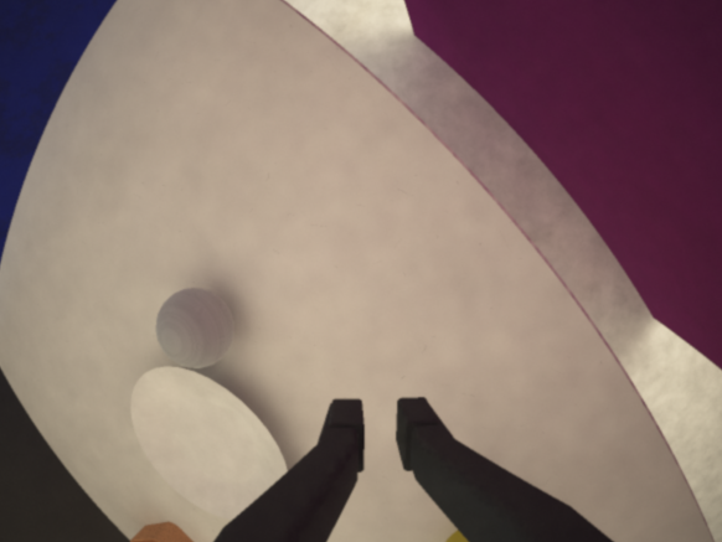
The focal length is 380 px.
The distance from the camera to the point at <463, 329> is 23.5 cm.
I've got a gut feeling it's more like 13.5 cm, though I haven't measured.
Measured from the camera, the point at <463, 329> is 23.5 cm away.
